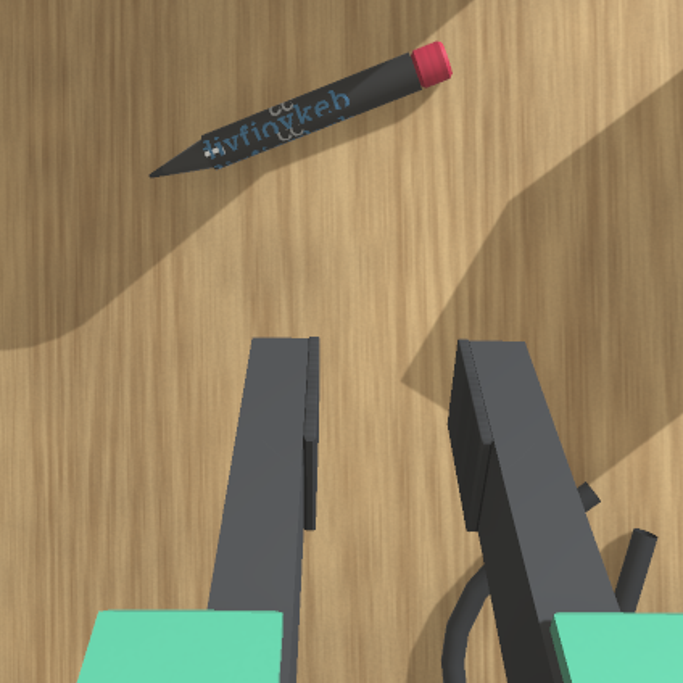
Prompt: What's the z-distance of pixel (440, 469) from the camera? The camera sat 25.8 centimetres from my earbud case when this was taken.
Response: 20.3 centimetres.

